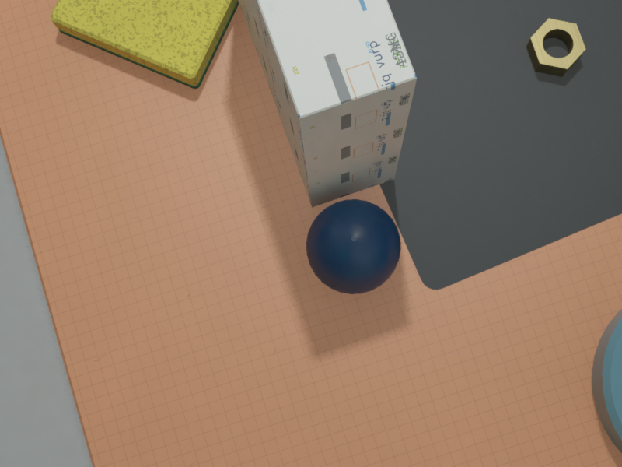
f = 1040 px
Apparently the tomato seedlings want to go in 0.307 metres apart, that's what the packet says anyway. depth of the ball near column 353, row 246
0.626 metres.
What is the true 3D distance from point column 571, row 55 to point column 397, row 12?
0.12 metres.
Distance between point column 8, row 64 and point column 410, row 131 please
0.279 metres.
